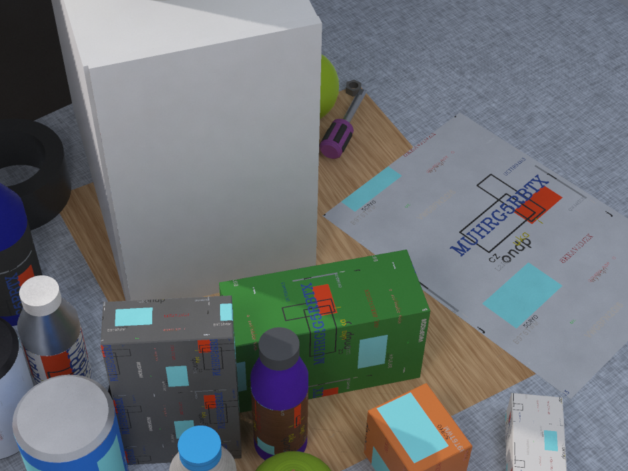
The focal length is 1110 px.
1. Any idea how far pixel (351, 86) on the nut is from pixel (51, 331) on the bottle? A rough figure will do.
about 48 centimeters
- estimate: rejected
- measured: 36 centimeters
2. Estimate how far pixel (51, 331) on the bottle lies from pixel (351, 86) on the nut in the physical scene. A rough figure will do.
36 centimeters
